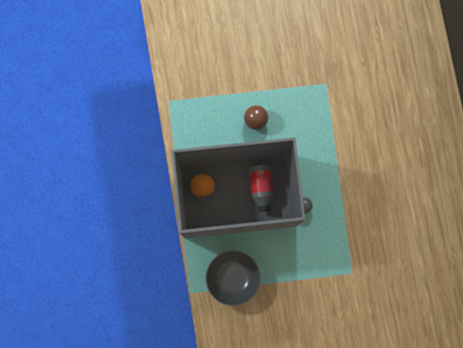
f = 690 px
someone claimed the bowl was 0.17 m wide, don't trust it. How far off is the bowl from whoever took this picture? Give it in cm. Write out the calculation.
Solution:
Real size ≈ 14.2 cm
Edge pixels: (205, 278), (260, 278)
Size in pixels = 260 − 205 = 55 px
Distance = focal length × real size ÷ size in pixels = 690 × 14.2 ÷ 55 = 178.1 cm
